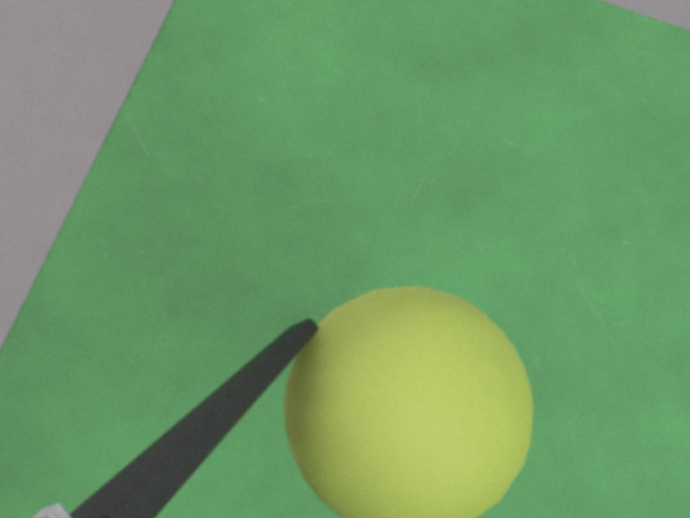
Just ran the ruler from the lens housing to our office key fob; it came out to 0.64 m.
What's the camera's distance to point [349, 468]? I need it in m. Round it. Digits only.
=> 0.46
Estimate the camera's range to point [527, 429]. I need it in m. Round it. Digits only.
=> 0.47
